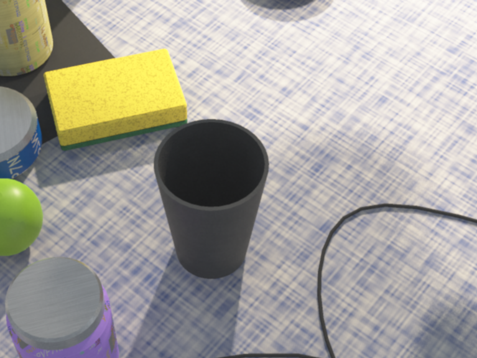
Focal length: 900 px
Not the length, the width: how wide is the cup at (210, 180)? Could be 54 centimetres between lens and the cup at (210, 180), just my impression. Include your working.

Distance: about 62.6 cm
Opposite edges: (157, 183), (257, 211)
Apparent size = sqrt((257 - 157)^2 + (211 - 183)^2) = 104 px
Physical size = distance * apparent size / focal length = 62.6 * 104 / 900 = 7.2 cm
